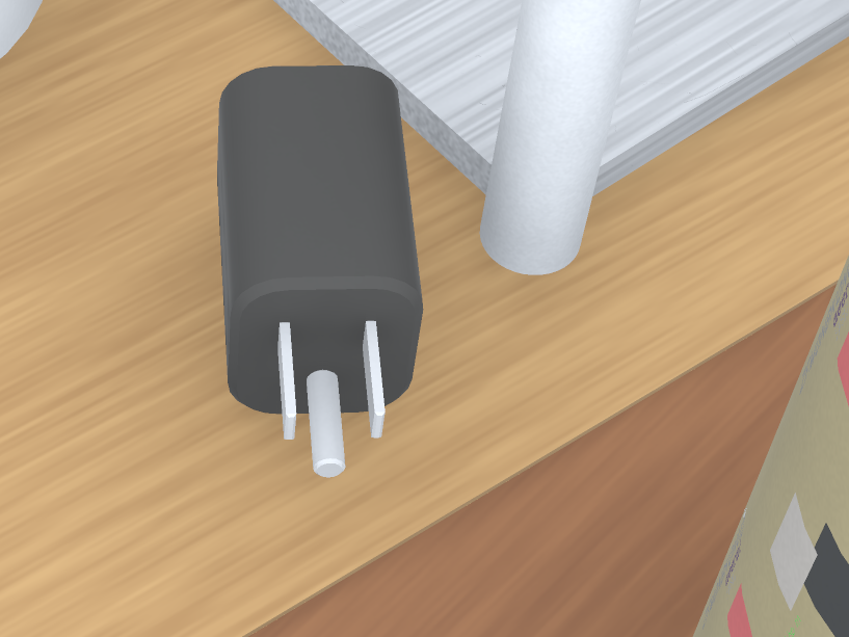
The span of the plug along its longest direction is 2.6 inches.
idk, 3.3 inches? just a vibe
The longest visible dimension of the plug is 2.6 inches.
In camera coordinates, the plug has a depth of 12.4 inches.
